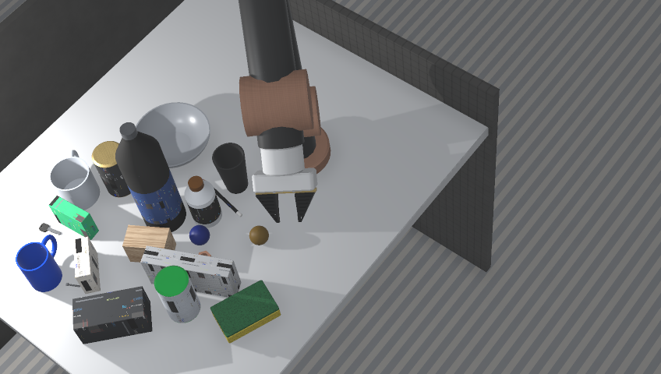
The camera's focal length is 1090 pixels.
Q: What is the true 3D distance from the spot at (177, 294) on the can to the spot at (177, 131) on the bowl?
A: 0.48 m or so.
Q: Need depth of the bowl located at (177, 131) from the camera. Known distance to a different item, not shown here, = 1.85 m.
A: It's 2.39 m away.
